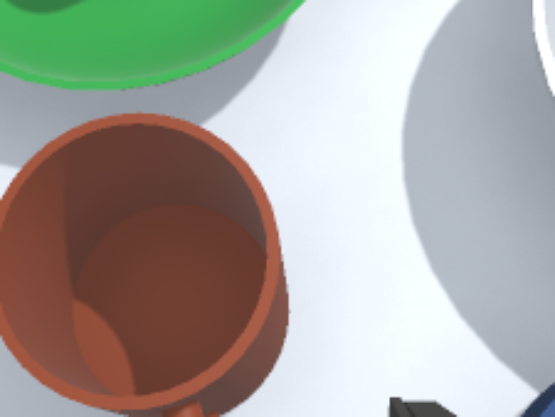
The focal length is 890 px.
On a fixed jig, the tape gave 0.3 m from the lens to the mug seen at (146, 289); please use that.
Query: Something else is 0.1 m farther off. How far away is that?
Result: 0.4 m.
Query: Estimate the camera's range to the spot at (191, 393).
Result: 0.213 m.
